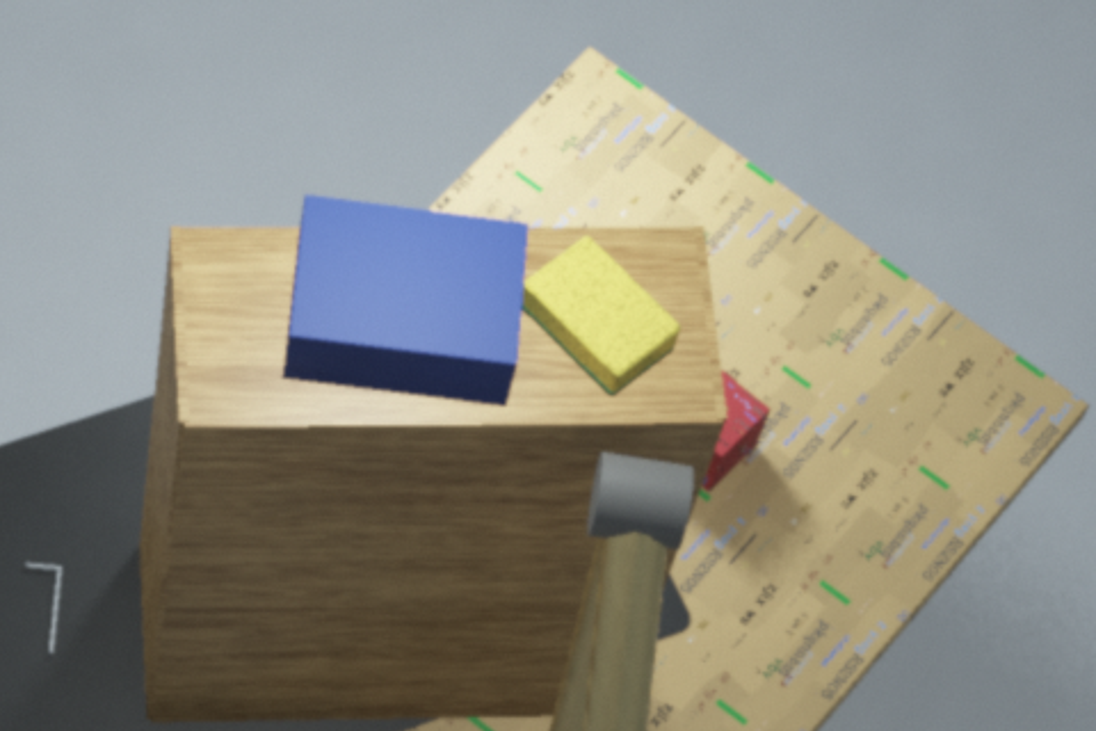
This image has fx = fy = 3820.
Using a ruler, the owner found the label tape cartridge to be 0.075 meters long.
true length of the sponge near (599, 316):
0.11 meters
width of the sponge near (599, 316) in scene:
0.07 meters
